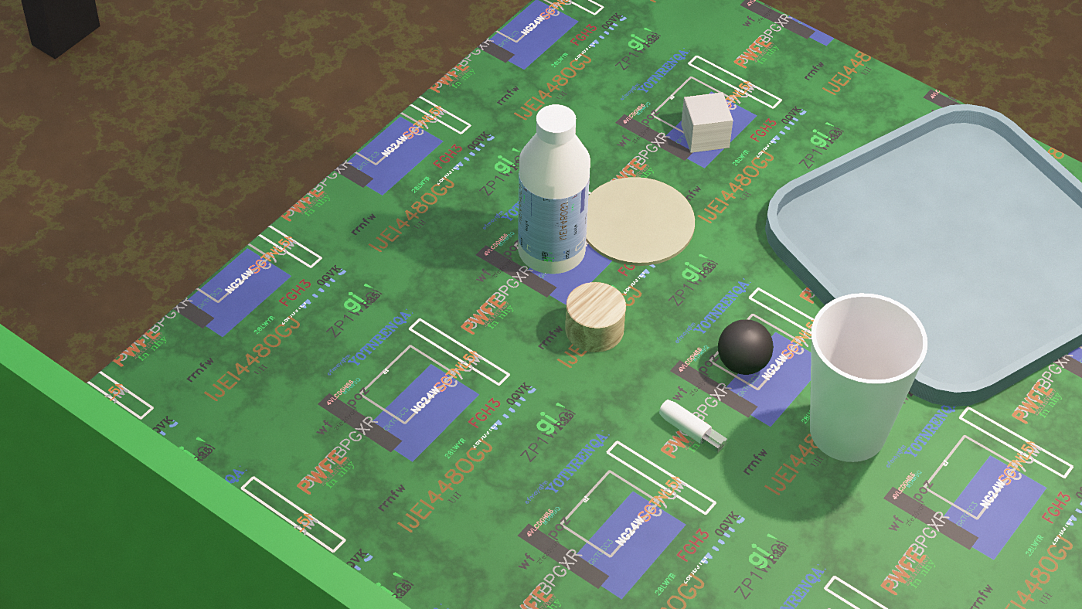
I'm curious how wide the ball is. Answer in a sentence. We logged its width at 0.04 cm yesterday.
That 0.04 cm doesn't fit this picture. I'd estimate 0.04 metres.
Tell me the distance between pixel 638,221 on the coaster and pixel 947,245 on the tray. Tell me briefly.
Around 0.25 metres, point to point.
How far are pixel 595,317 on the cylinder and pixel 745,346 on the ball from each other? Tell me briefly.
Close to 0.12 metres.
